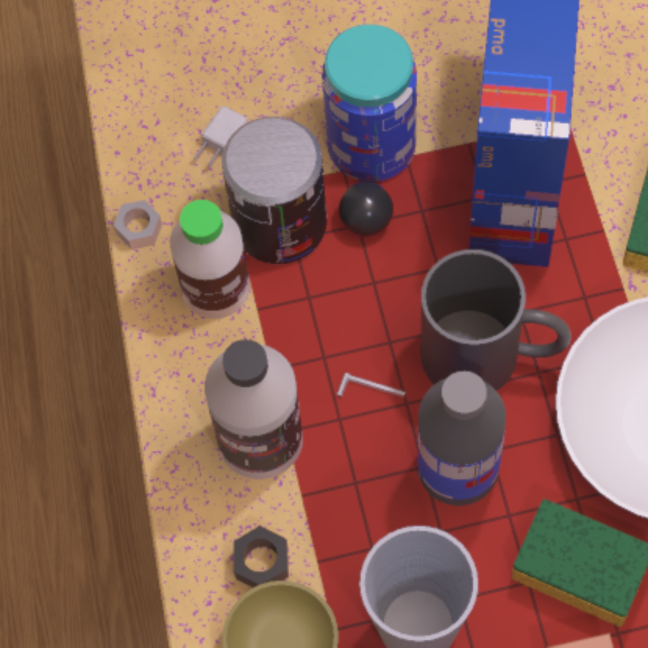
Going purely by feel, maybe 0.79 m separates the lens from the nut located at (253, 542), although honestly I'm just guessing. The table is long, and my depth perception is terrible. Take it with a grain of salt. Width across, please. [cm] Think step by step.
Depth ≈ 133.9 cm
Edges: (233, 556), (288, 556)
Apparent span = 288 − 233 = 55 px
Focal length ≈ 1870 px
Physical span = depth × apparent span ÷ focal length = 133.9 × 55 ÷ 1870 = 3.9 cm
